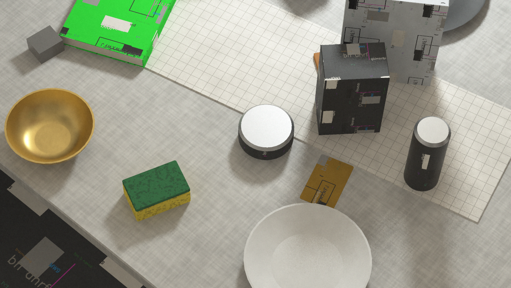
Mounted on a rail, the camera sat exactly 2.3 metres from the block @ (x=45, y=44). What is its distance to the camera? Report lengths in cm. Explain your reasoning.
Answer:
Distance: about 230.0 cm (as stated)
Answer: 230.0 cm
